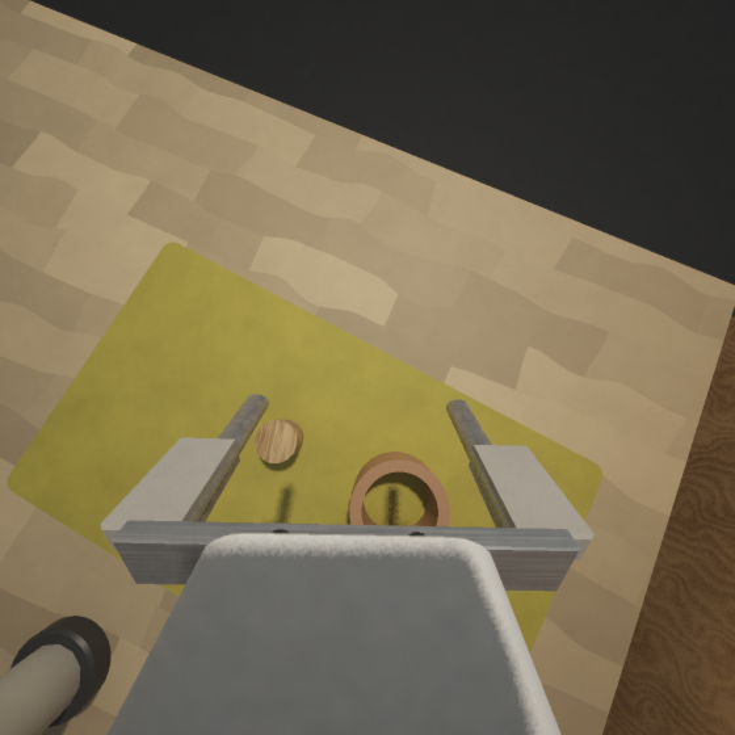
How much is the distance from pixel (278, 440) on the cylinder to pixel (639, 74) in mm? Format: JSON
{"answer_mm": 2255}
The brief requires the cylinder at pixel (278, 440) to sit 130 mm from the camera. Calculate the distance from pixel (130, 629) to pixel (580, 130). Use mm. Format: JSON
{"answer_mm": 2092}
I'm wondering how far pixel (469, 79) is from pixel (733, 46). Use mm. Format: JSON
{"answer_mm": 1280}
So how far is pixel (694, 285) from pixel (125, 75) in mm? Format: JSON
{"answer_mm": 832}
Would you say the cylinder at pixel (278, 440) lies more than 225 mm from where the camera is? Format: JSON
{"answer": true}
